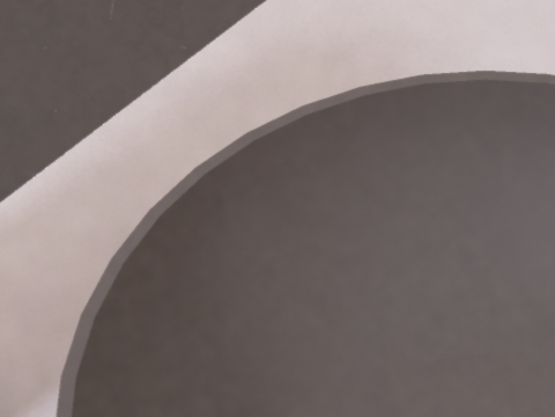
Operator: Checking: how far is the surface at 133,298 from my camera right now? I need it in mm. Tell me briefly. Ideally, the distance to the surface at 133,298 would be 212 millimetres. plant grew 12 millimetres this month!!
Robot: Maybe 262 millimetres.
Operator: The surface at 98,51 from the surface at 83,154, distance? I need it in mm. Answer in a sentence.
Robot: They're about 1135 millimetres apart.
